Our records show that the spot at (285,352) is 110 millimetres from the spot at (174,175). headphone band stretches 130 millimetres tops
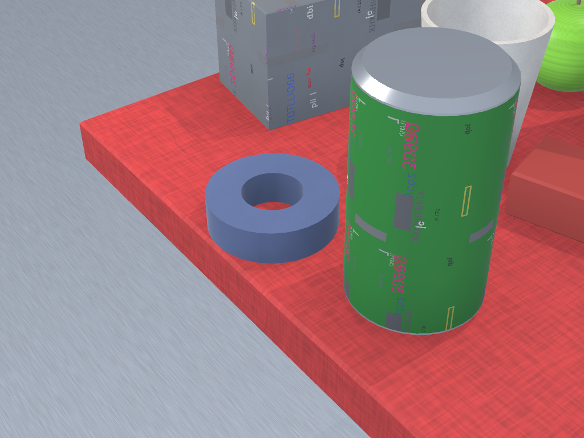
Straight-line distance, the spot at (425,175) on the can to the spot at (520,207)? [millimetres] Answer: 116 millimetres
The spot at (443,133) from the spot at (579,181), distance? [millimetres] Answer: 124 millimetres
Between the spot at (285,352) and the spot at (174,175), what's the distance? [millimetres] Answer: 110 millimetres
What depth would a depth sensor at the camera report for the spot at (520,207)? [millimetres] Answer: 396 millimetres
